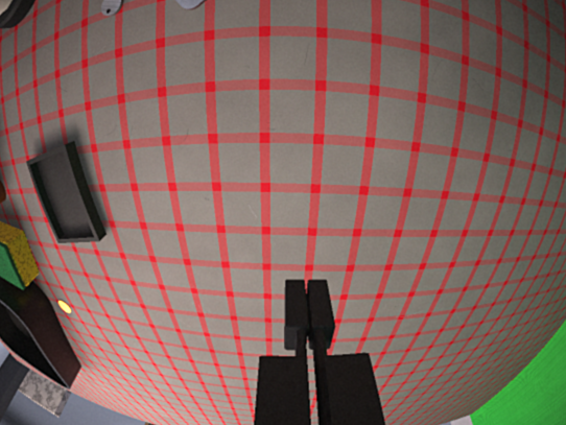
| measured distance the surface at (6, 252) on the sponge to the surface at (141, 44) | 0.279 m. |
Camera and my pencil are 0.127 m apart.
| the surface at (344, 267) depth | 0.209 m. |
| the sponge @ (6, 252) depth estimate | 0.177 m. |
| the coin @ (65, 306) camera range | 0.263 m. |
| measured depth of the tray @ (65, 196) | 0.182 m. |
